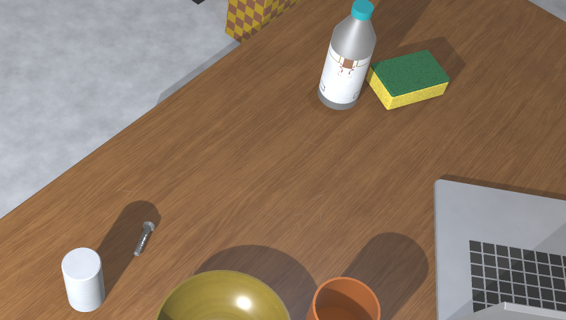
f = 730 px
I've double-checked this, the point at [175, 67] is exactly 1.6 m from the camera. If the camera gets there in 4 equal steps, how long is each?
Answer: 0.4 m.
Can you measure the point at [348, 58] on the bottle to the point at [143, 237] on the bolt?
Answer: 0.287 m.
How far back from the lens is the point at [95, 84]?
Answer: 1.538 m.
